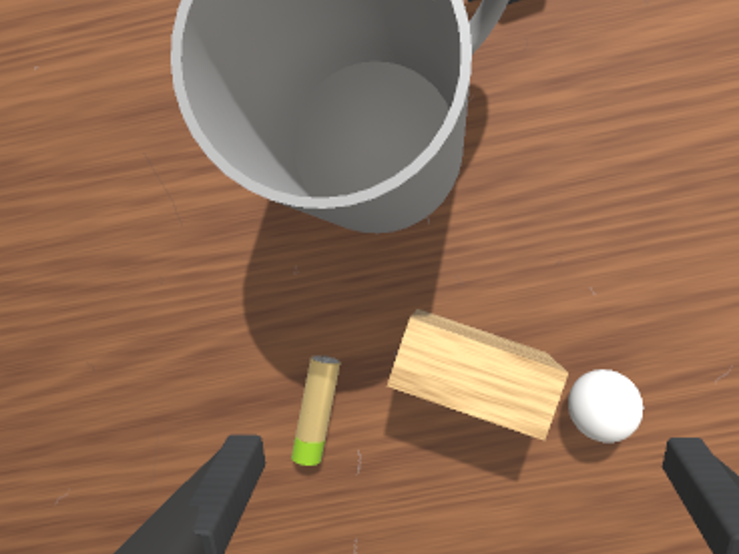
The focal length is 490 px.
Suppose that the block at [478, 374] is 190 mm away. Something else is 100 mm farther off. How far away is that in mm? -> 290
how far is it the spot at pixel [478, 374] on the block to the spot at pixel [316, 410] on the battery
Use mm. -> 84
